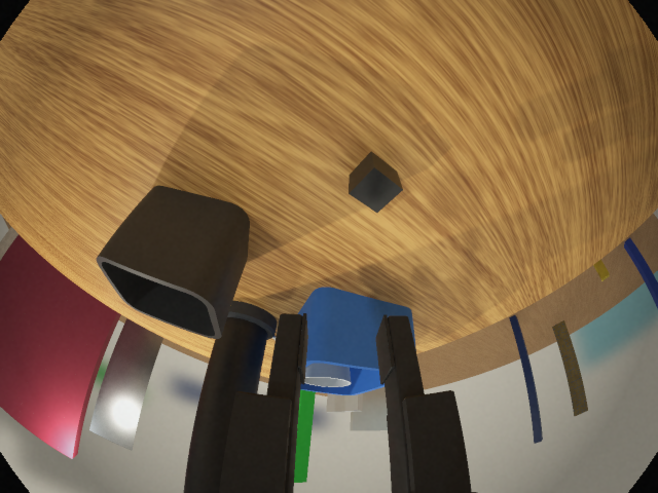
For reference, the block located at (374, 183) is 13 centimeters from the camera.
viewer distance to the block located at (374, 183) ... 13 centimeters
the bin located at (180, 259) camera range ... 13 centimeters
